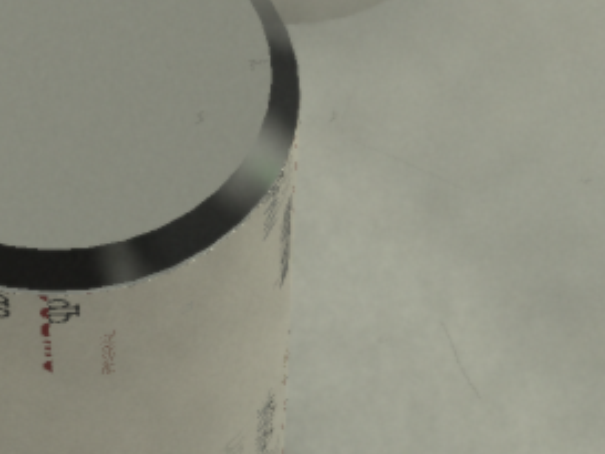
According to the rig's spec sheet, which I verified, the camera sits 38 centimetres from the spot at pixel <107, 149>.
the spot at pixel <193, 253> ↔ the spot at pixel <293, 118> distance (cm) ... 2
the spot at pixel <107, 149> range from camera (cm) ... 38
